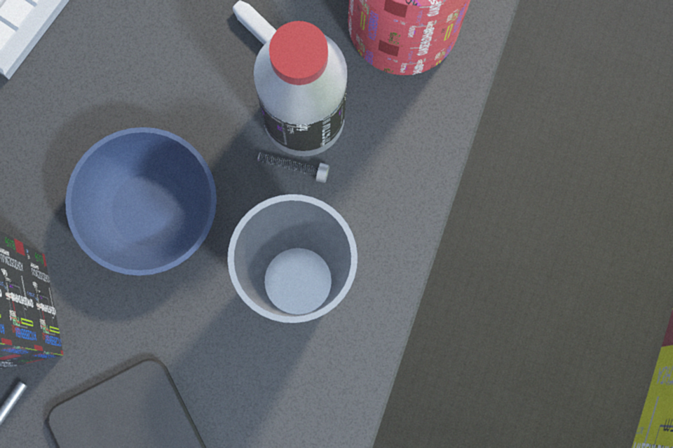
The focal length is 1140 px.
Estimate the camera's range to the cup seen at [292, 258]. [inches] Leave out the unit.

27.2

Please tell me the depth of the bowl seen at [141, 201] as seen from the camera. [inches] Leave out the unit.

27.4

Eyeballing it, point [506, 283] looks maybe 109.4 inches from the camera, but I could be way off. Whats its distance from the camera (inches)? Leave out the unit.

55.9

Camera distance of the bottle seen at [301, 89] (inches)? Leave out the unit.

23.3

